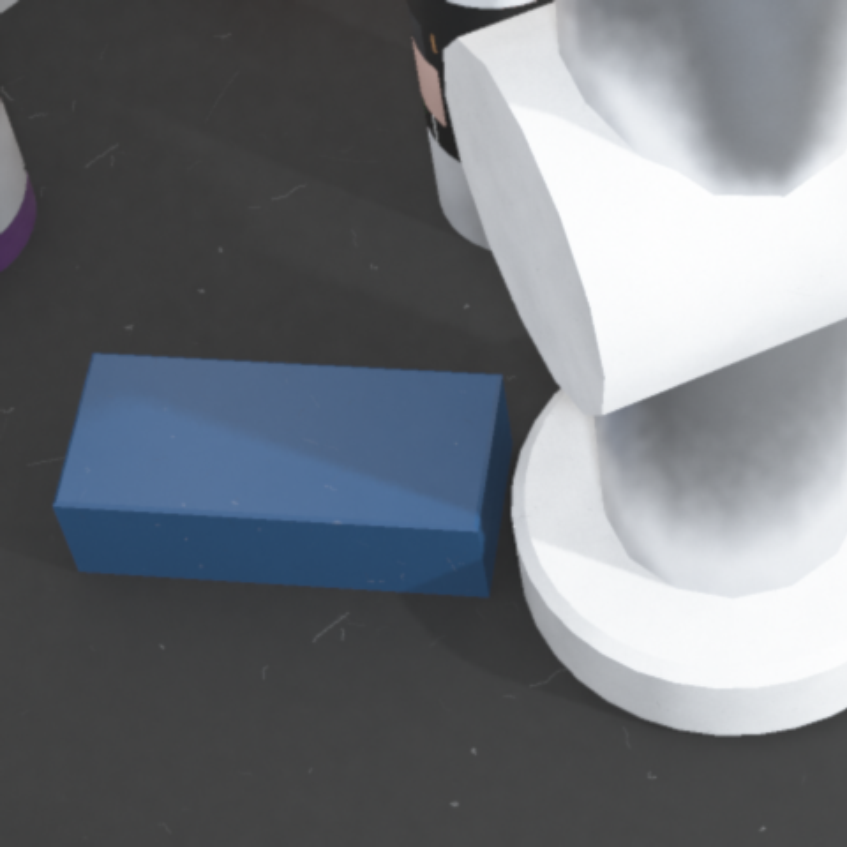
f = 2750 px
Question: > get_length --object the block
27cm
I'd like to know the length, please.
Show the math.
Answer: Actual size ≈ 27.0 cm (your figure)
Answer: 27.0 cm
